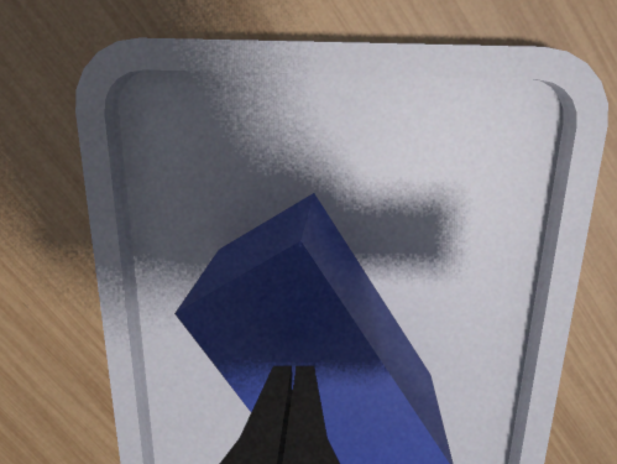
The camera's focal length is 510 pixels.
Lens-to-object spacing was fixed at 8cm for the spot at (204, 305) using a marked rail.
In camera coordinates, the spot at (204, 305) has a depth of 8cm.
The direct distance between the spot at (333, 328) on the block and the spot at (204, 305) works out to 2cm.
